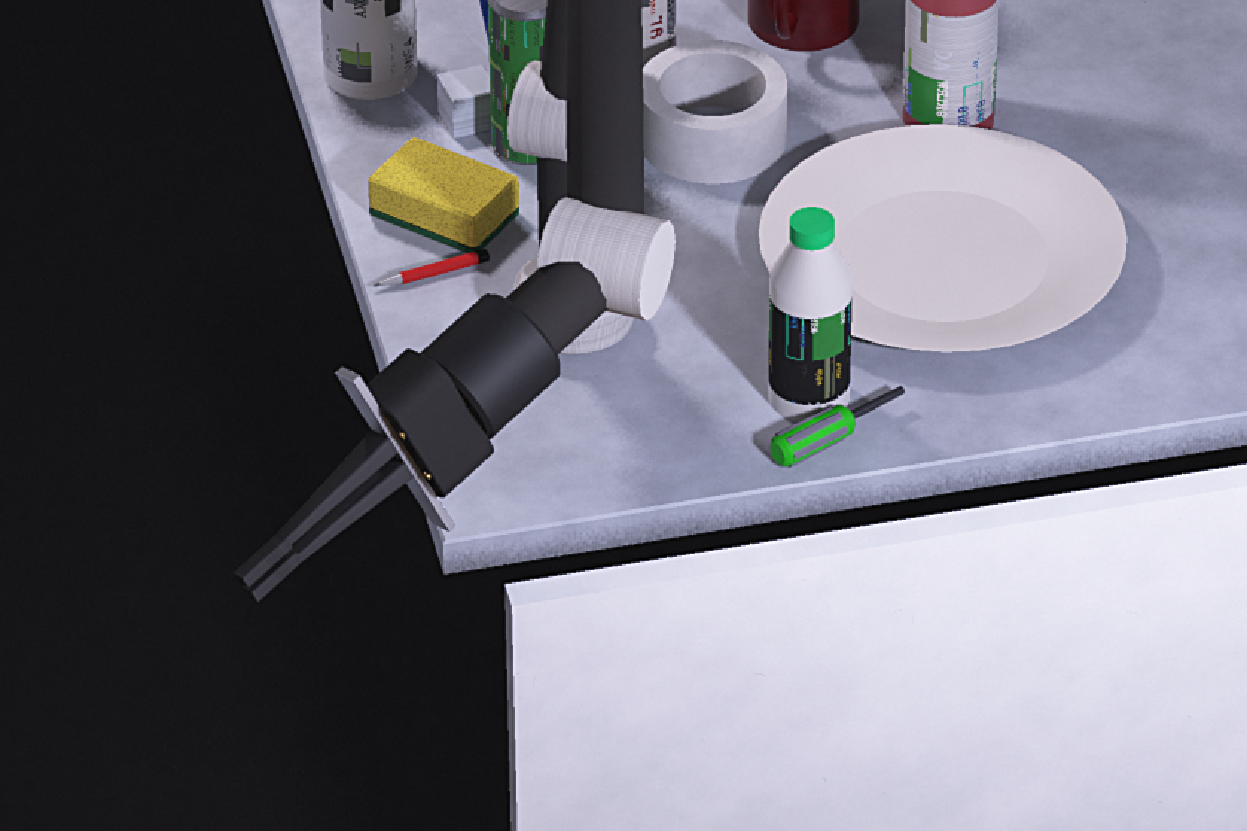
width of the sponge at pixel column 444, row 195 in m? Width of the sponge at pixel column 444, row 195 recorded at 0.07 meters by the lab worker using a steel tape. 0.07 meters, as you mentioned.
